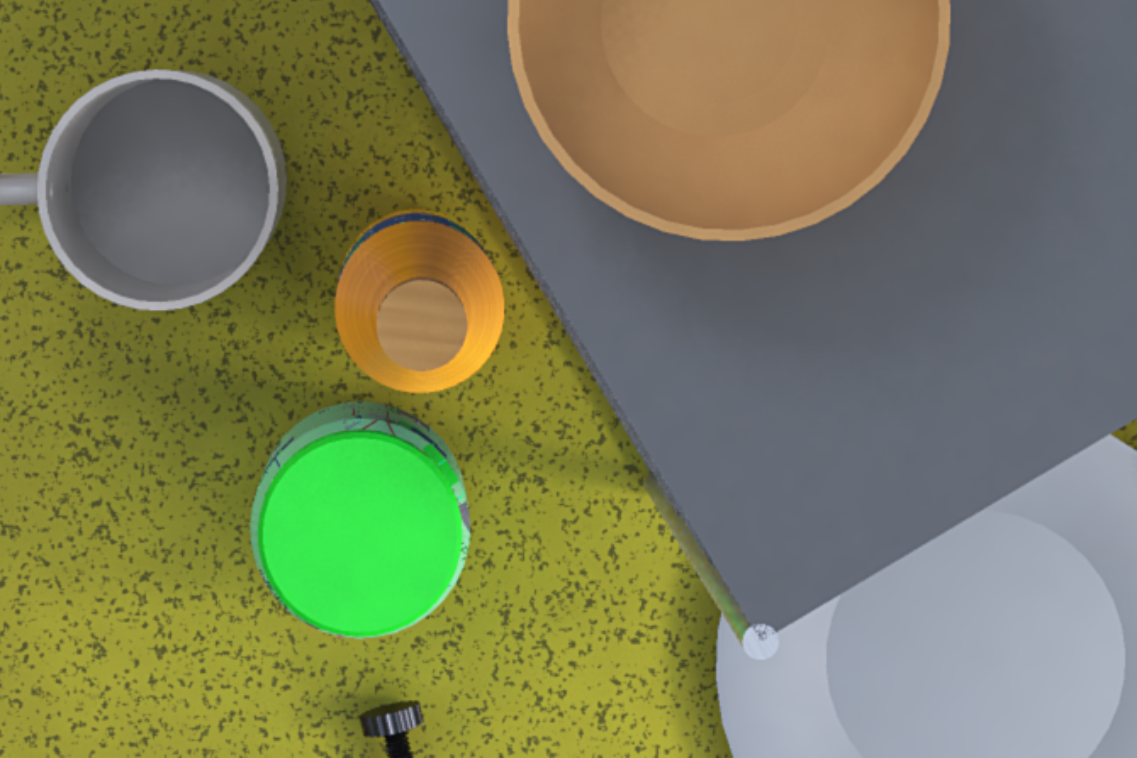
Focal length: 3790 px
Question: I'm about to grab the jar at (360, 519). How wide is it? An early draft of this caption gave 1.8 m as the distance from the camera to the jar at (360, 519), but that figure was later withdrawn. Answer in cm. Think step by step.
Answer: Depth ≈ 137.7 cm
Opposite edges: (252, 519), (469, 519)
Apparent span = 469 − 252 = 217 px
Actual span = depth × apparent span / focal length = 137.7 × 217 / 3790 = 7.9 cm
